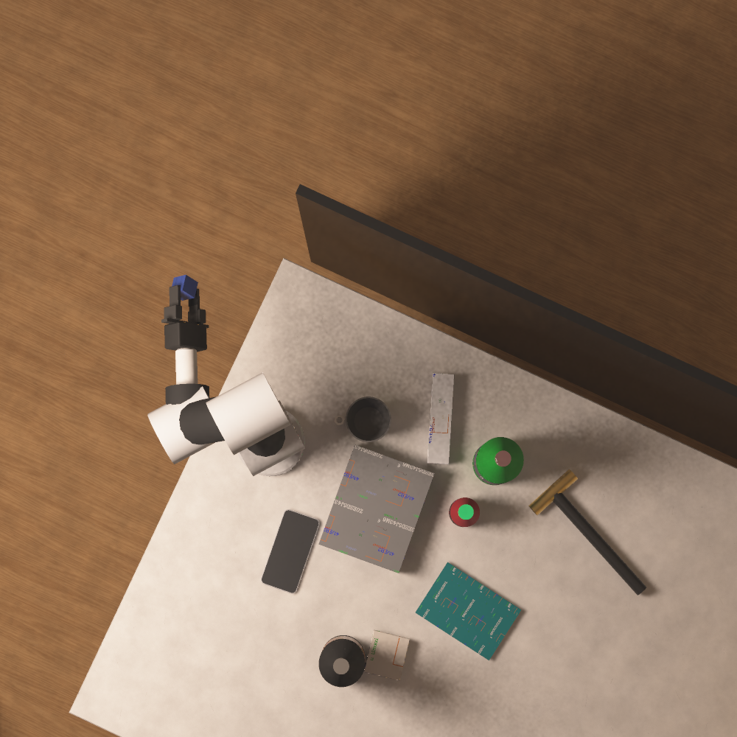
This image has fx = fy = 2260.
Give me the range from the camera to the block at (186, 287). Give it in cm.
421
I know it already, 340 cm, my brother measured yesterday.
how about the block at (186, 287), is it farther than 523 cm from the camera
No
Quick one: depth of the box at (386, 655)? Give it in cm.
364
